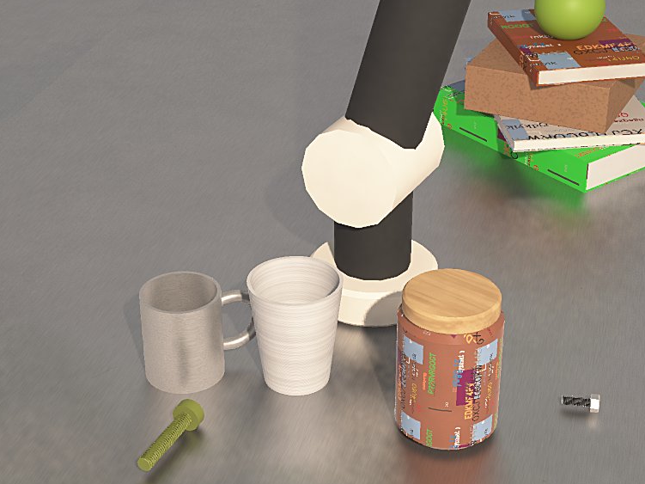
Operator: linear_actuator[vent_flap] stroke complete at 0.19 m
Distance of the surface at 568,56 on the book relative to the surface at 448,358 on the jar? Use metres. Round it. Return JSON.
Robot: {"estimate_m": 0.55}
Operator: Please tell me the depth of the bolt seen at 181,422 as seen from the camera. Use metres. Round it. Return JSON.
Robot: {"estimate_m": 1.03}
